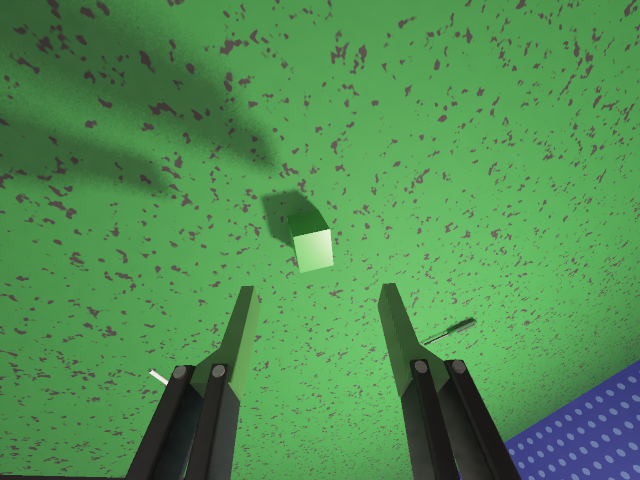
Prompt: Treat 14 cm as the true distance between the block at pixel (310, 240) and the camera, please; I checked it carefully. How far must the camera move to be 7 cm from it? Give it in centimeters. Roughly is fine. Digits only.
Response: 7

